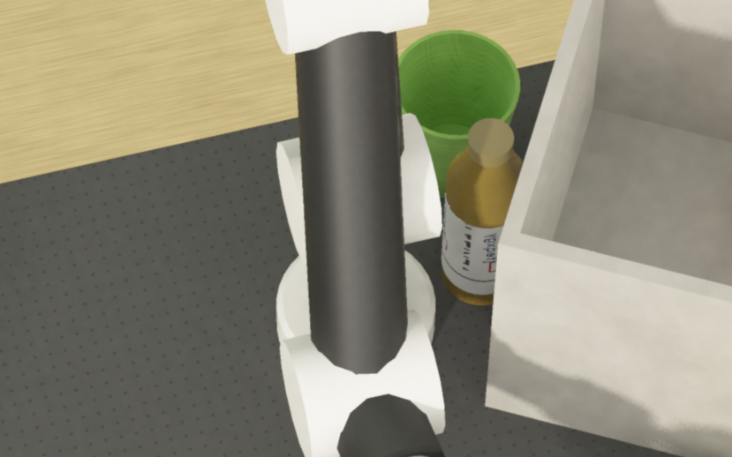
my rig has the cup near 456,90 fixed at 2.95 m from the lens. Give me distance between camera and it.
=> It's 2.95 m, as stated.
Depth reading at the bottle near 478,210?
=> 2.8 m.
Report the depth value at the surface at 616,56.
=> 2.92 m.
